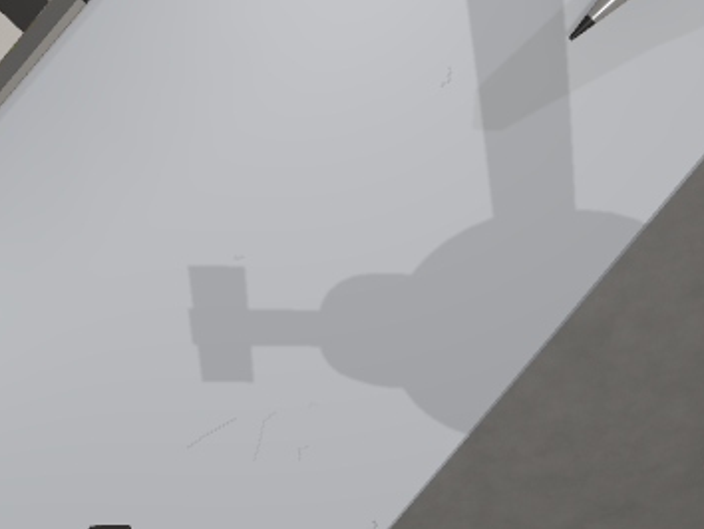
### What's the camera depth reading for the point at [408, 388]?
about 17.4cm

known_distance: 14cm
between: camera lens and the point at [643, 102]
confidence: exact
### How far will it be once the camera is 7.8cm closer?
6.2cm

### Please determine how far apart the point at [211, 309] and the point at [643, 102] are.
about 10.1cm

